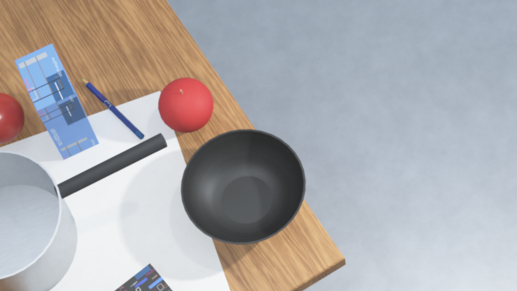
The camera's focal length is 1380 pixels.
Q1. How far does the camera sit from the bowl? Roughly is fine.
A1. The camera is 2 meters from the bowl.

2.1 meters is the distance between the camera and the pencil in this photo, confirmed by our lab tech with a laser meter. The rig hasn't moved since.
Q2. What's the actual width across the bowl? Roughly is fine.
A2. 0.2 meters wide.

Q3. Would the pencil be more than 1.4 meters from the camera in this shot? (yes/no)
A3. Yes.

